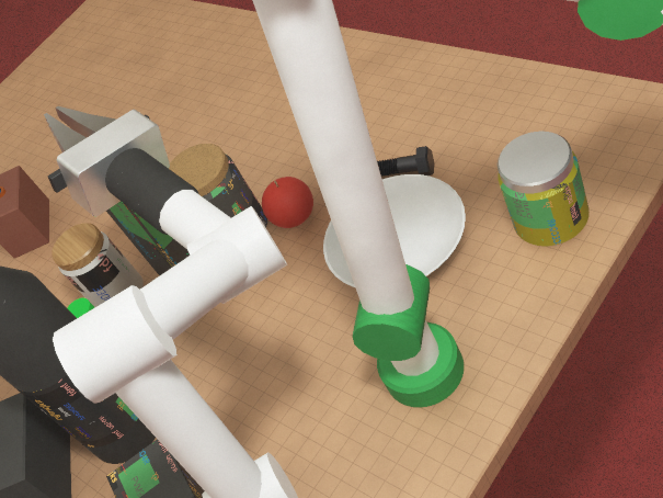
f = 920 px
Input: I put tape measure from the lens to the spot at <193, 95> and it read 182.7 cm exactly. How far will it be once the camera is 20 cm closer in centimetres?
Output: 162.7 cm
